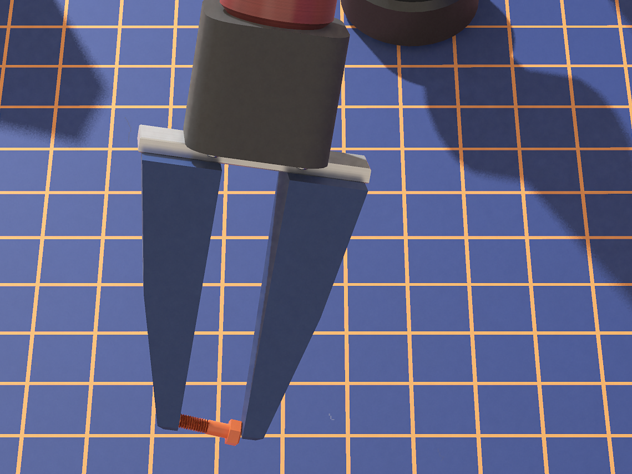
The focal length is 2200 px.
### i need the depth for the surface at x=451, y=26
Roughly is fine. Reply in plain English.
The range from the camera to the surface at x=451, y=26 is 1.28 m.

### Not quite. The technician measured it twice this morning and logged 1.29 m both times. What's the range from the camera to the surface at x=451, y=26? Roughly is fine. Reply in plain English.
The camera is separated from the surface at x=451, y=26 by 1.29 m.

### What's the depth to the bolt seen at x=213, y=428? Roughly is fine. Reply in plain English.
Seen from the camera, the bolt seen at x=213, y=428 lies at a depth of 0.89 m.

